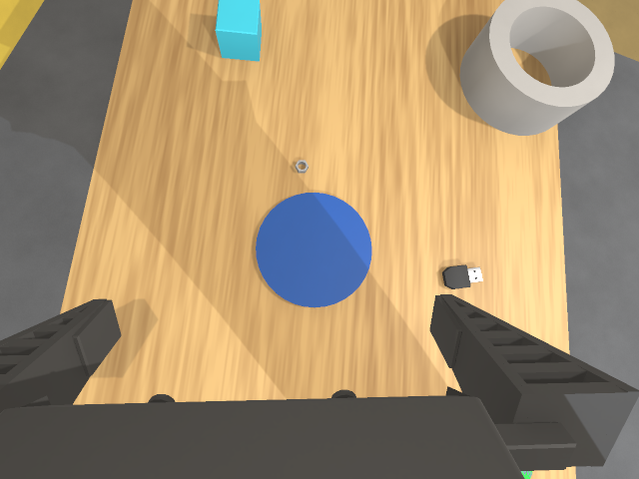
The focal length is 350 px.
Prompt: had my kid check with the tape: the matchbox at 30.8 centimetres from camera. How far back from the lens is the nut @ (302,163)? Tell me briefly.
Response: Approximately 29.4 centimetres.

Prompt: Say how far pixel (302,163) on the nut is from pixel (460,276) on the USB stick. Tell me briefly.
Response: roughly 16.2 centimetres

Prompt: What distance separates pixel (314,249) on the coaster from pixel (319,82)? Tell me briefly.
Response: Roughly 15.3 centimetres in a straight line.

